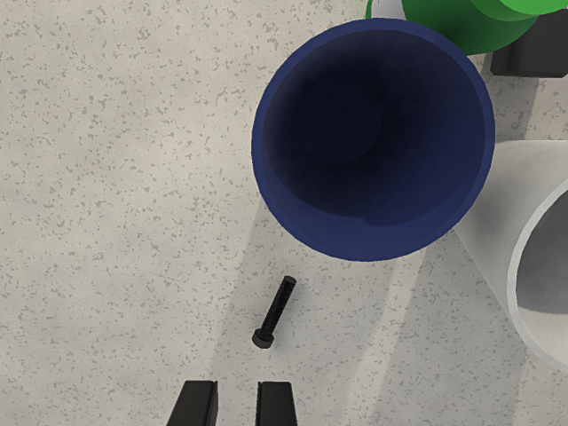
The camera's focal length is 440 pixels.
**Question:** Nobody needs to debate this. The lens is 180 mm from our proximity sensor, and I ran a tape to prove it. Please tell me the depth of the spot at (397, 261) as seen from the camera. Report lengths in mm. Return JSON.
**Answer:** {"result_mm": 250}

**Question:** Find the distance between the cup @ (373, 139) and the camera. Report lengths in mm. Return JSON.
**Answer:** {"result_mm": 226}

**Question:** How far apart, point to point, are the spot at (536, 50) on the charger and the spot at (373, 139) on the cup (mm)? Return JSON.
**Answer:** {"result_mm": 81}

